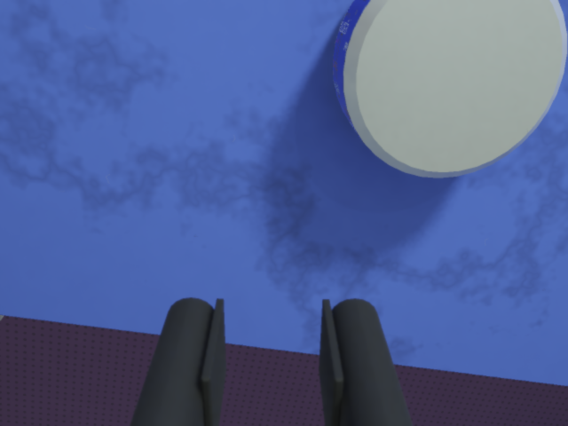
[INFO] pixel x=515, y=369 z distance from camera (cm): 30
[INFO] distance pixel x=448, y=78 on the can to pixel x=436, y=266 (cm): 11.1
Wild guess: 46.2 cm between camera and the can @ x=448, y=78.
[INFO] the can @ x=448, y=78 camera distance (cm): 18.9
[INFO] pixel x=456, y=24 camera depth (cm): 18.1
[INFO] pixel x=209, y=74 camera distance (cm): 21.7
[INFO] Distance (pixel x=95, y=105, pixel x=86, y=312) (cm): 11
